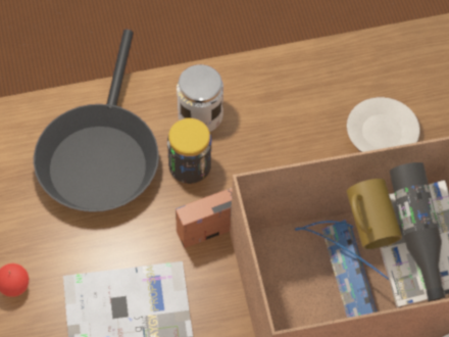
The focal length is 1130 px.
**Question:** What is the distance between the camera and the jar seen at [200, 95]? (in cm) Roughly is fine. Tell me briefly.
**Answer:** Maybe 214 cm.

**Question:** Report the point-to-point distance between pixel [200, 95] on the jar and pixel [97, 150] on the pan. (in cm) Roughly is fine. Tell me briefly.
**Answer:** About 24 cm, straight-line.

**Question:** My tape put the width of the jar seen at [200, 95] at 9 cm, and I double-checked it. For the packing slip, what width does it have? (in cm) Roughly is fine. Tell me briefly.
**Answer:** 9 cm

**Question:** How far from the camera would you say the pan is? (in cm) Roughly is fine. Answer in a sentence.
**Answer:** It's 232 cm away.

